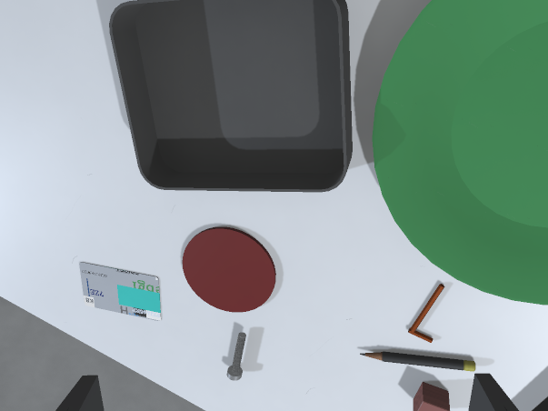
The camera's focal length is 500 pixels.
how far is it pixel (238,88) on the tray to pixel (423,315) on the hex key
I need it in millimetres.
245 mm
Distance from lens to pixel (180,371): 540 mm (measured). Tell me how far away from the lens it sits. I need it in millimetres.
540 mm
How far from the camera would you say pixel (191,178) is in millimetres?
416 mm
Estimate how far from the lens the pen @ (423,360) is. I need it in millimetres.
446 mm
